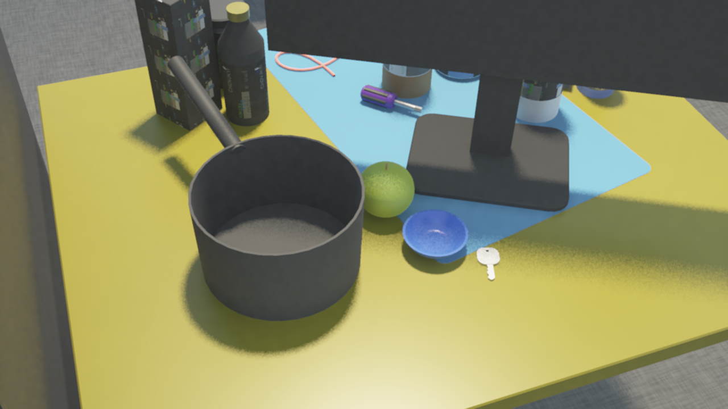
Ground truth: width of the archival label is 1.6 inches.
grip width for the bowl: 3.2 inches
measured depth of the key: 41 inches
